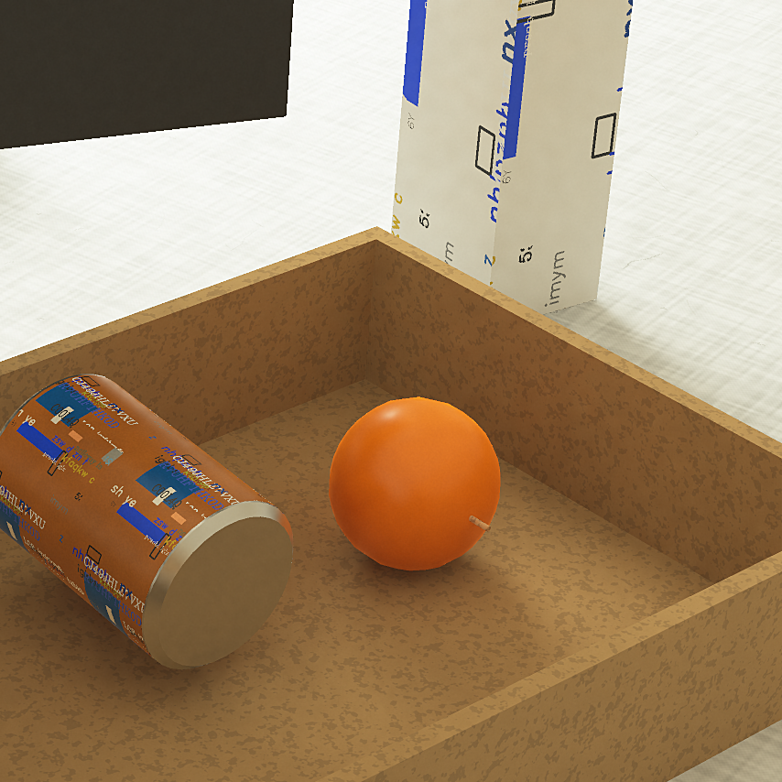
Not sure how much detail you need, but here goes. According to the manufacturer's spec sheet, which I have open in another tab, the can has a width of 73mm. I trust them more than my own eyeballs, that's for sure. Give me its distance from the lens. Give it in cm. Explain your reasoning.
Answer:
Actual span ≈ 7.3 cm (given)
Endpoints: (78, 593), (196, 445)
Apparent span = √((196 − 78)² + (593 − 445)²) = 189 px
Focal length ≈ 3110 px
Distance = focal length × actual span / apparent span = 3110 × 7.3 / 189 = 120.1 cm
